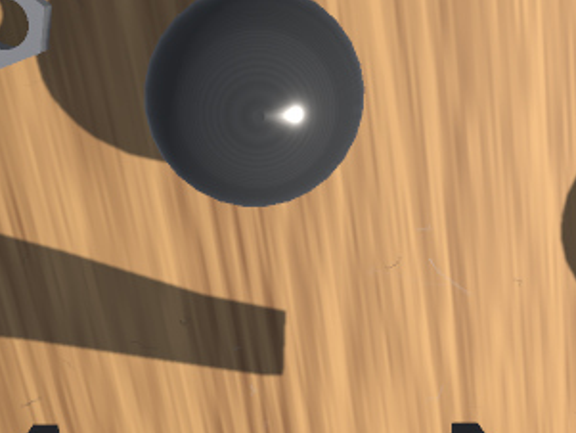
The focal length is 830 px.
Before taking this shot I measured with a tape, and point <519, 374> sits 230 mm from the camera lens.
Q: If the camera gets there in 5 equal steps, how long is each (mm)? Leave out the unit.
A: 46
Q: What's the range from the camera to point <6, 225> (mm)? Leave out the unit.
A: 208
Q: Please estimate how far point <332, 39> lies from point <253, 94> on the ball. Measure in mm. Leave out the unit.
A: 21
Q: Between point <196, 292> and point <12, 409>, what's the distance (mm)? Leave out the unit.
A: 61
